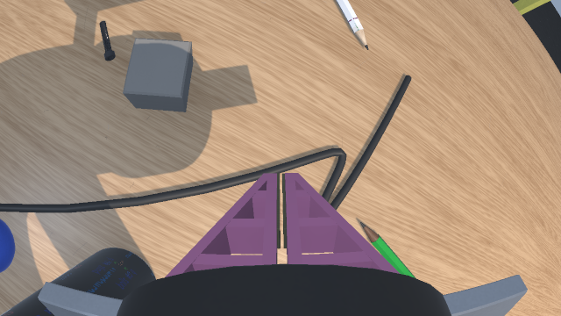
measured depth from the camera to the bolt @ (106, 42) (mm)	157
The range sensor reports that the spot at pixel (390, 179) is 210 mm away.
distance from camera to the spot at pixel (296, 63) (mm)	198
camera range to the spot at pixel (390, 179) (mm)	210
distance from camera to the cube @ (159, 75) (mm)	140
